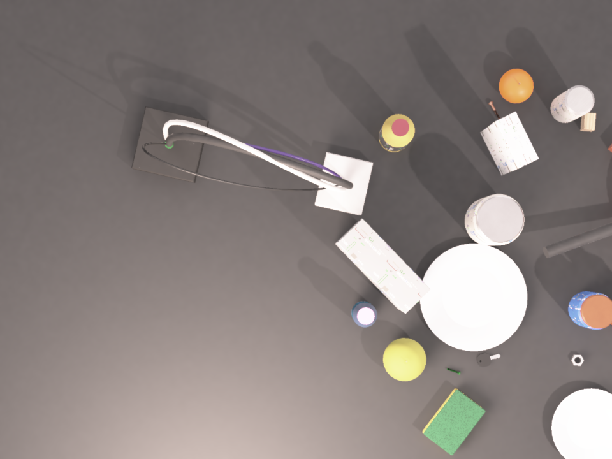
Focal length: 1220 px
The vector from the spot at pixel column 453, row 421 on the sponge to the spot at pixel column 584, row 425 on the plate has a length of 0.25 m.
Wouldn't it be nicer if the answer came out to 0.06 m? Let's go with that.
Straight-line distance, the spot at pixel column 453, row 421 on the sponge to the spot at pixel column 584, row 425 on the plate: 0.25 m.
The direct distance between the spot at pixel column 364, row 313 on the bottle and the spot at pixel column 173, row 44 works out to 0.62 m.
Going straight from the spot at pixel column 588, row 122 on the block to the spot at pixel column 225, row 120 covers 0.67 m.
